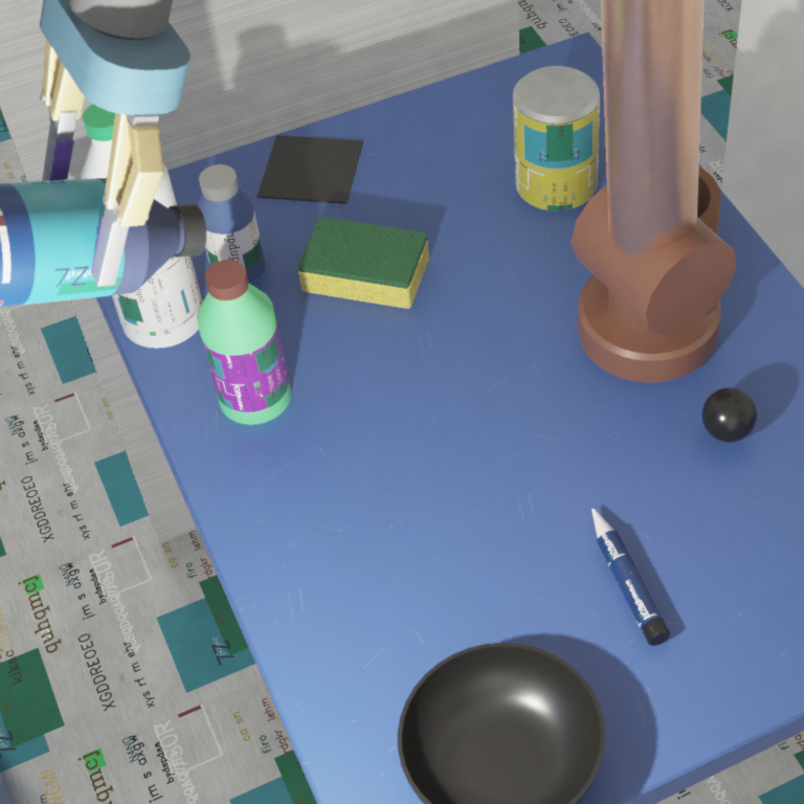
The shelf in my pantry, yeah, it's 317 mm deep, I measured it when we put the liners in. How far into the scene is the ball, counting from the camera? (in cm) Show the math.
Physical size ~ 4.1 cm
Edge pixels: (710, 396), (748, 433)
Size in pixels = sqrt((748 - 710)**2 + (433 - 396)**2) = 53 px
Focal length ~ 1540 px
Depth = focal length * physical size / size in pixels = 1540 * 4.1 / 53 = 119.1 cm
